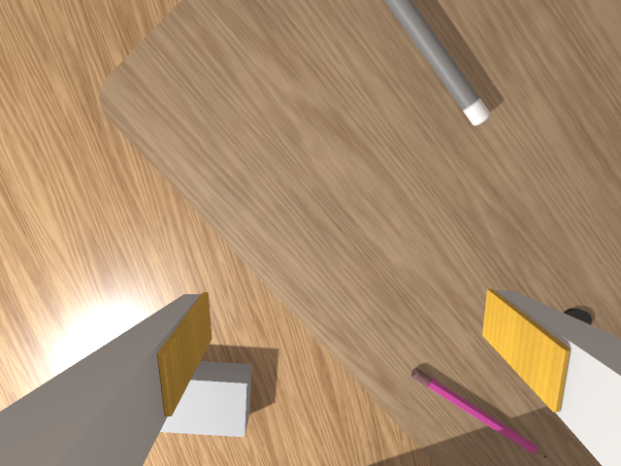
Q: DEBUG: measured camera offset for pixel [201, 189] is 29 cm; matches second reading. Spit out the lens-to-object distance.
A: 29 cm.
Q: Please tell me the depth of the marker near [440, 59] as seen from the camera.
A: 25.5 cm.
